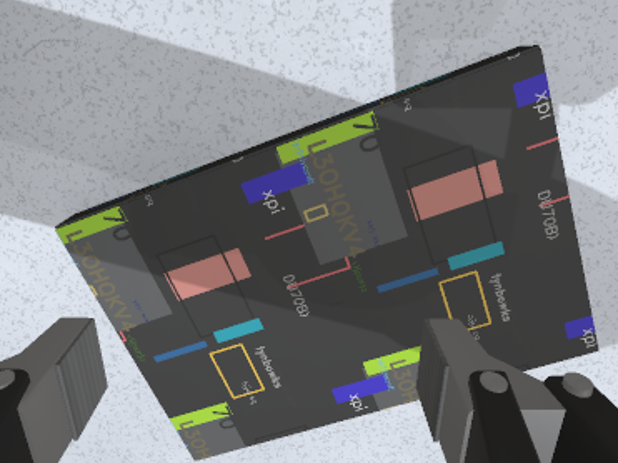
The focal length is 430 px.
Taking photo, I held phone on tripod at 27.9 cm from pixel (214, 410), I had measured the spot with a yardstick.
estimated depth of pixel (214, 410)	27.9 cm
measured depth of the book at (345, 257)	23.6 cm
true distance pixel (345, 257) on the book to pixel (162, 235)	10.1 cm
